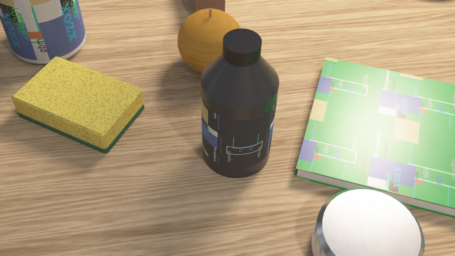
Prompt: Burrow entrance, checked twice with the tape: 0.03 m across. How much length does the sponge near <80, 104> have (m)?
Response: 0.111 m

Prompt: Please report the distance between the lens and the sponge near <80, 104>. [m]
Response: 0.496 m

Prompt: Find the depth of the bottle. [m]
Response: 0.406 m

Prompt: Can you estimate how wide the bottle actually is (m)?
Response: 0.062 m

